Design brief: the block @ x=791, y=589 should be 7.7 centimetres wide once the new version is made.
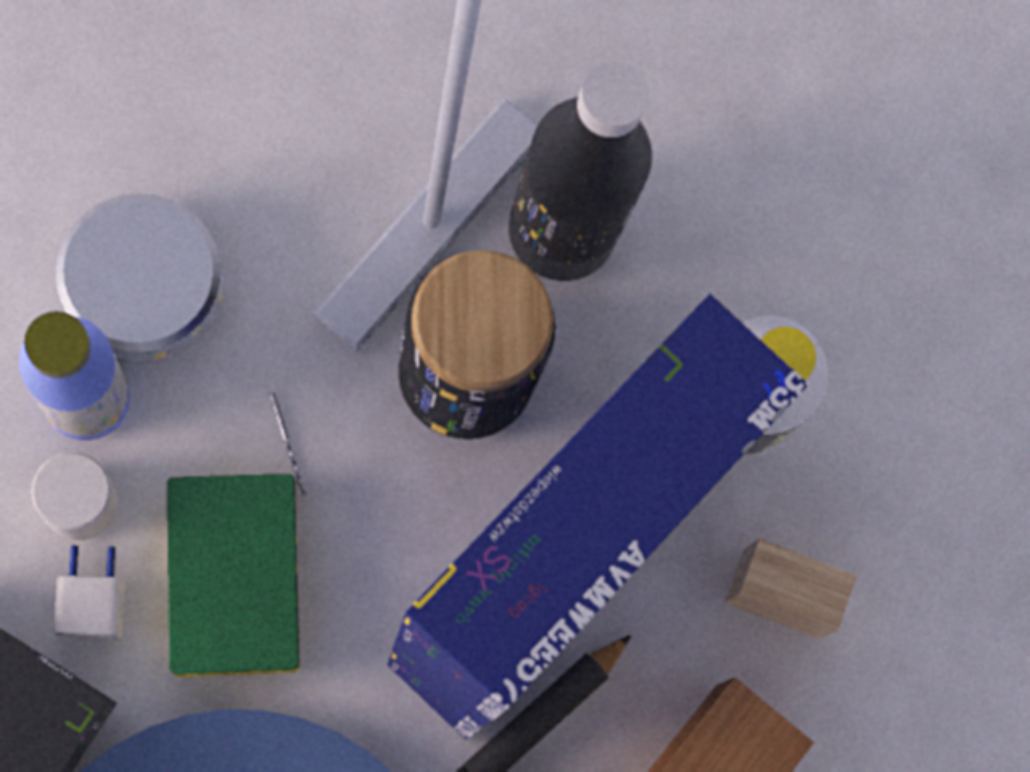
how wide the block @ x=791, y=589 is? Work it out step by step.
Depth ≈ 118.9 cm
Edge pixels: (737, 569), (844, 609)
Span in the image = √((844 - 737)² + (609 - 569)²) = 114 px
Focal length ≈ 2310 px
Actual span = depth · span in the image / focal length = 118.9 · 114 / 2310 = 5.9 cm
